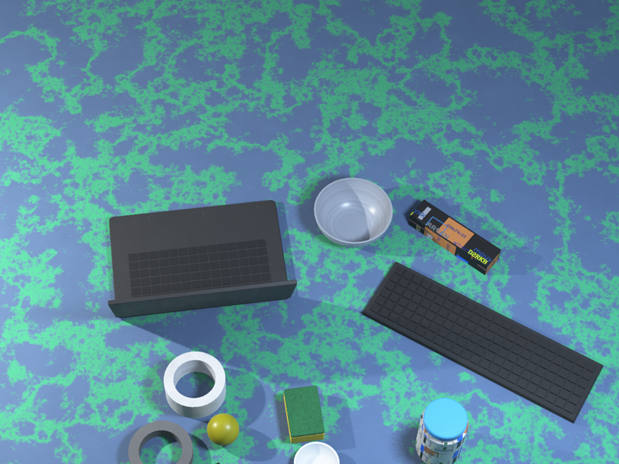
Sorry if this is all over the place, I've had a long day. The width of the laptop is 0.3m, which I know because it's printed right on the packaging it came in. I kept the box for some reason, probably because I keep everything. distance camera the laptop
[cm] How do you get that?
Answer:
Real size = 30.0 cm (your figure)
Endpoints: (112, 267), (282, 248)
Size in pixels = sqrt((282 - 112)^2 + (267 - 248)^2) = 171 px
Focal length ≈ 1330 px
Depth = focal length * real size / size in pixels = 1330 * 30.0 / 171 = 233.3 cm
